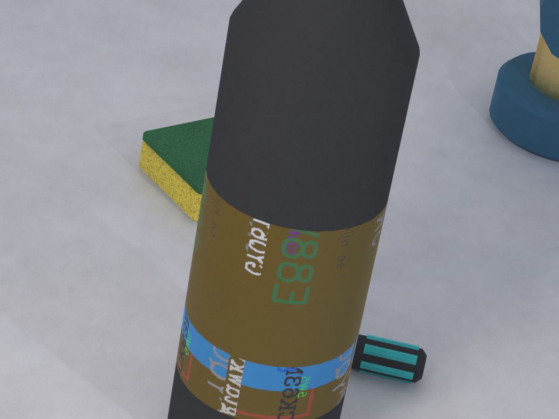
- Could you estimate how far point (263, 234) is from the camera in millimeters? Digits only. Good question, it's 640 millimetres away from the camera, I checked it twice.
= 640
